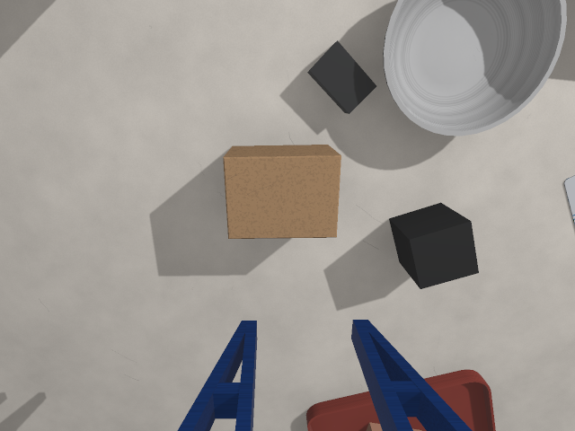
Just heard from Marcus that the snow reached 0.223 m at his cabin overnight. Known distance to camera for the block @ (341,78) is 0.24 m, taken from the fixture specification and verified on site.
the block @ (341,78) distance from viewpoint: 0.24 m
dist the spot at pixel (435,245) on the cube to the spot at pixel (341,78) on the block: 0.144 m
